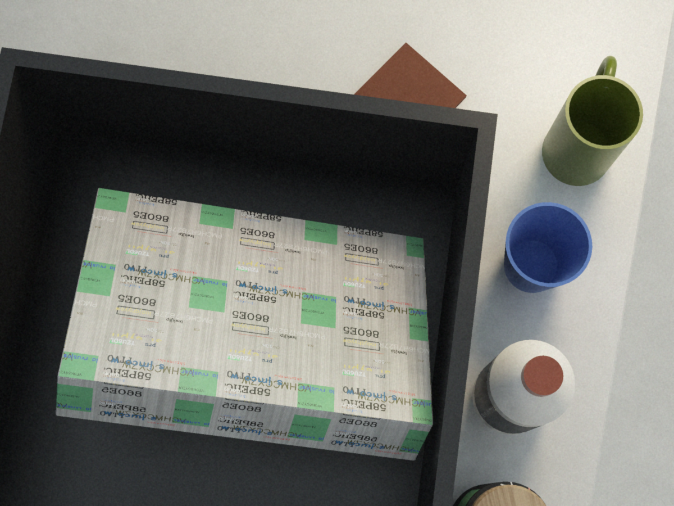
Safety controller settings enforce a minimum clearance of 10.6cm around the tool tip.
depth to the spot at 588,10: 109.6cm.
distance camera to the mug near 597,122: 105.6cm.
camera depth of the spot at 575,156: 98.4cm.
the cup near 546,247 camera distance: 104.1cm.
